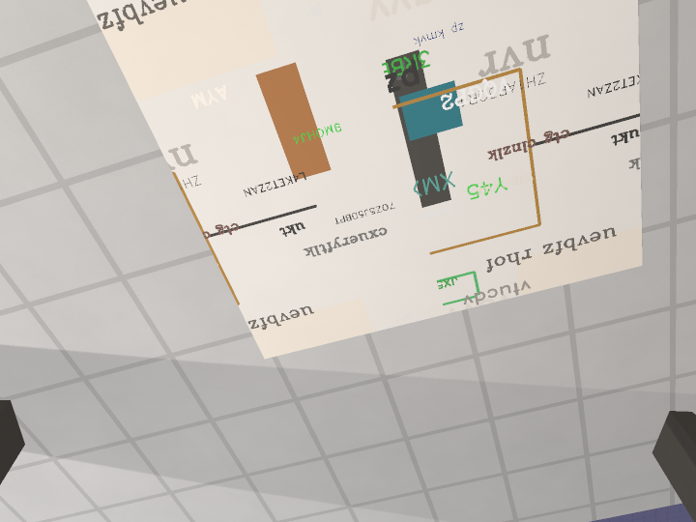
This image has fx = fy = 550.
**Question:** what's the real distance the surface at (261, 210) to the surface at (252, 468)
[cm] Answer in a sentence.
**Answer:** The Euclidean distance from the surface at (261, 210) to the surface at (252, 468) measures 19 cm.

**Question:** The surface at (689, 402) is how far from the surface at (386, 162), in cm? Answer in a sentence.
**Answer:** The segment joining the surface at (386, 162) and the surface at (689, 402) has a length of 25.1 cm.

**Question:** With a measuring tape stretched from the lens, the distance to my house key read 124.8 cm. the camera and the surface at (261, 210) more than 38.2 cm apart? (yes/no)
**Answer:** no

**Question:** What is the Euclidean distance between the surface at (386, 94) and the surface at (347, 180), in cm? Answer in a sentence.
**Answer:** The straight-line distance between the surface at (386, 94) and the surface at (347, 180) is 4.3 cm.

